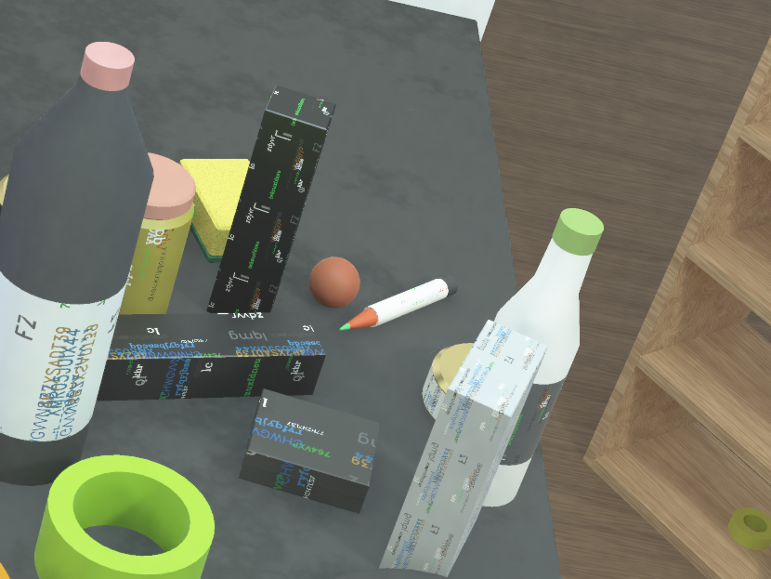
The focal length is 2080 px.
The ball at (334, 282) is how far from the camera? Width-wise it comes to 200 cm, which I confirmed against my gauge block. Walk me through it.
200 cm can't be right, so I'll go by the picture.
True size ≈ 3.8 cm
Endpoints: (309, 282), (359, 282)
Size in pixels = 359 - 309 = 50 px
Depth = focal length × true size / size in pixels = 2080 × 3.8 / 50 = 158.1 cm
